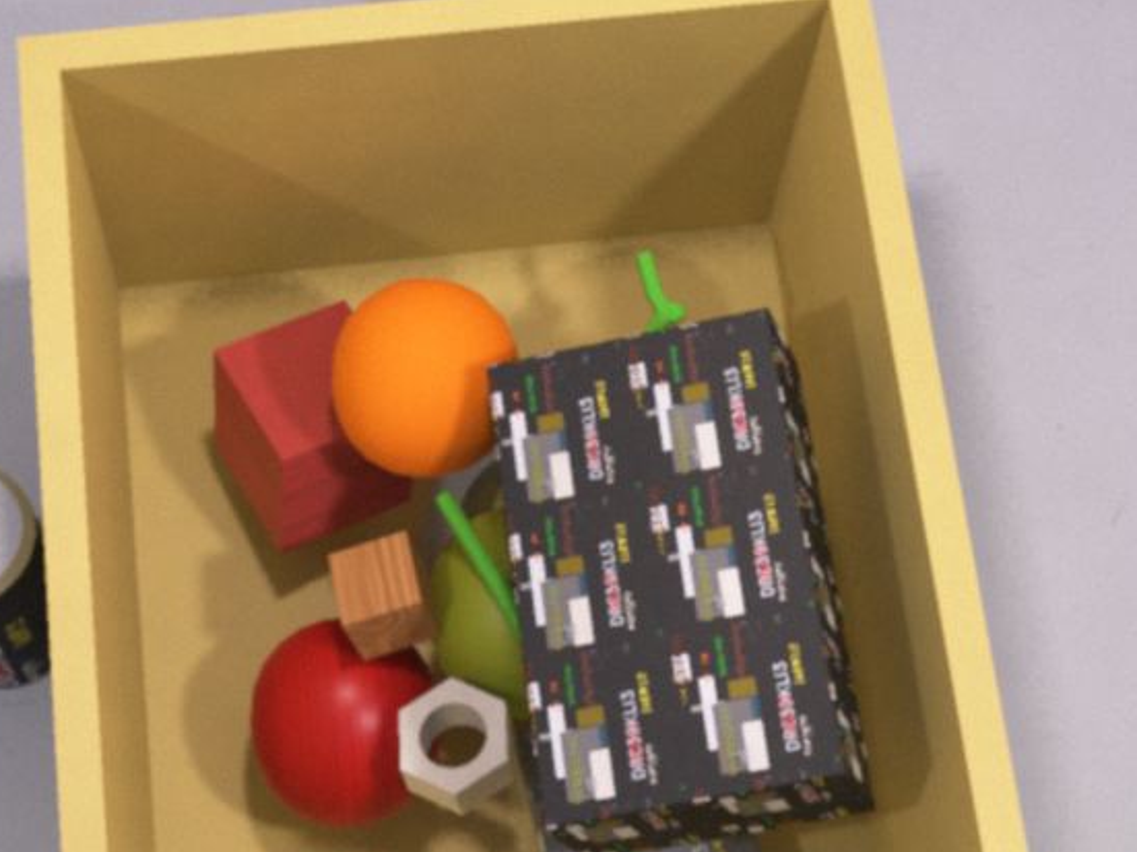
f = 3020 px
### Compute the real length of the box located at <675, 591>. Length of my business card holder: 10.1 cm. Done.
17.2 cm

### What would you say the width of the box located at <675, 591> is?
10.7 cm

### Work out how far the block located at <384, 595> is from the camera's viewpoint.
109.1 cm

